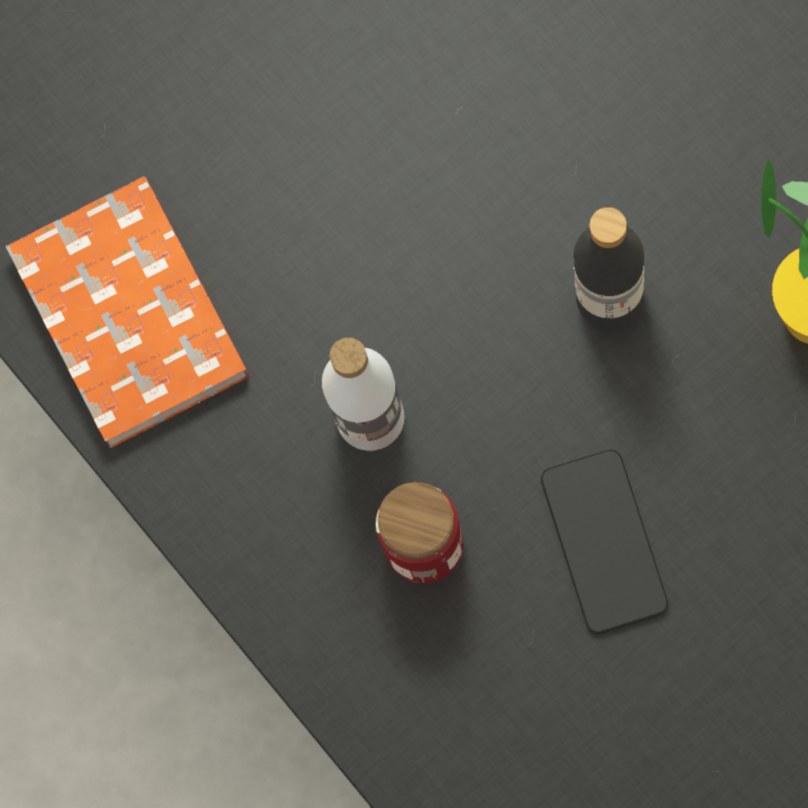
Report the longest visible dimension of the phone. About 15 cm, I think.
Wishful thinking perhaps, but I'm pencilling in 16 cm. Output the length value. Somewhere around 15 cm.
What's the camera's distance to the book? Maybe 282 cm.
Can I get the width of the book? I'd say 14 cm.
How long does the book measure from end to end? close to 21 cm
